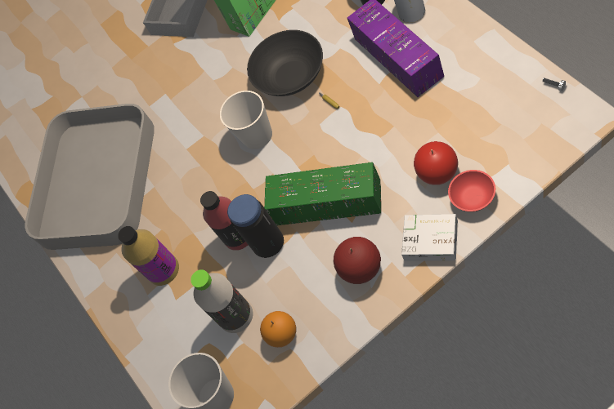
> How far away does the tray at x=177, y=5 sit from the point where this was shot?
about 197 centimeters
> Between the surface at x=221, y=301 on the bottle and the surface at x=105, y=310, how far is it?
about 30 centimeters
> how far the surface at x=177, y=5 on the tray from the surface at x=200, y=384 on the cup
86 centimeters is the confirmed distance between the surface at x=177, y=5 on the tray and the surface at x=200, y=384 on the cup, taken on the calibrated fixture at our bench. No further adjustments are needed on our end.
86 centimeters
